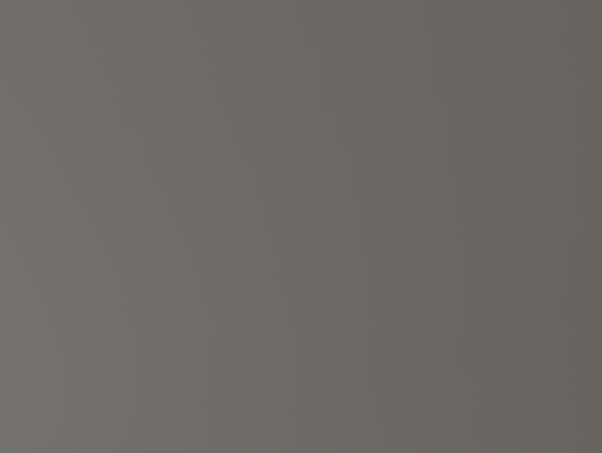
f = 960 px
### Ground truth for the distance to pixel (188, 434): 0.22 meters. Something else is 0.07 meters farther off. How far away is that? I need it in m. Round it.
It works out to 0.29 meters.

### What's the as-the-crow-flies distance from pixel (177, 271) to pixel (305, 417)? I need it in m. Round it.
It comes to 0.05 meters.

